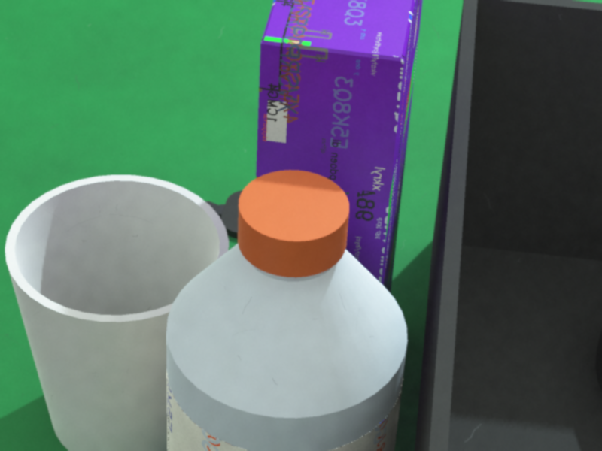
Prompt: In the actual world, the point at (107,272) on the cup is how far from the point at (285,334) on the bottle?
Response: 152mm

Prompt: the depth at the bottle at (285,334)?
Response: 455mm

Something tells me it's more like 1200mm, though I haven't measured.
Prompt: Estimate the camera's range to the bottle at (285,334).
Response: 455mm

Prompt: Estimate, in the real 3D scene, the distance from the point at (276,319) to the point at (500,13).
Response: 195mm

